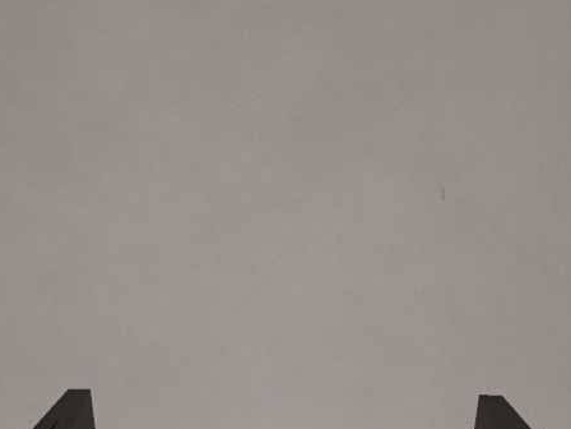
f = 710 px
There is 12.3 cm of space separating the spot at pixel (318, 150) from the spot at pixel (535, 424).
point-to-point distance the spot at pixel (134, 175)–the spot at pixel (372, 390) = 10.7 cm
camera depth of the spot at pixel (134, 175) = 20.9 cm
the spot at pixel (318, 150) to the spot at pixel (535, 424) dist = 12.3 cm
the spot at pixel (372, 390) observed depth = 23.9 cm
